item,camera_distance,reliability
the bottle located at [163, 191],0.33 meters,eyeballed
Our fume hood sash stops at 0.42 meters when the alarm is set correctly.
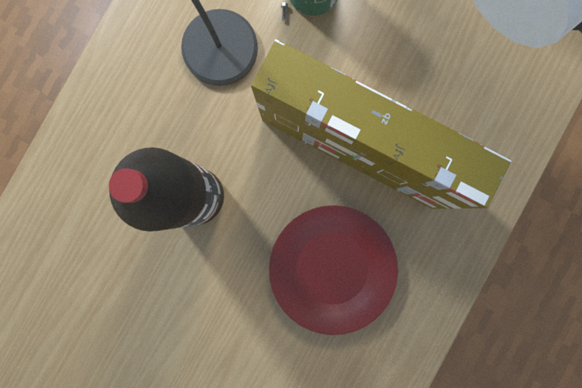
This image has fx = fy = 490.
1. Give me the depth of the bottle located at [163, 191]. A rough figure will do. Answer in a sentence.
The camera is separated from the bottle located at [163, 191] by 0.47 meters.
